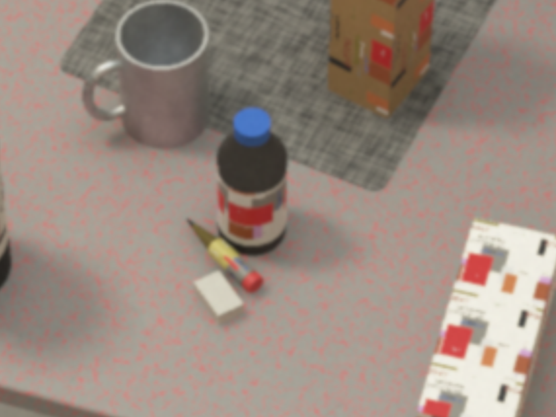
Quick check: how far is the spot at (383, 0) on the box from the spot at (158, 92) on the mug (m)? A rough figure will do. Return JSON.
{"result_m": 0.2}
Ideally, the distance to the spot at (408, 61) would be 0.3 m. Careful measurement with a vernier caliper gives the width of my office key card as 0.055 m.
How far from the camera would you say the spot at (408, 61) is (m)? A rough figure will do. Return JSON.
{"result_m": 2.3}
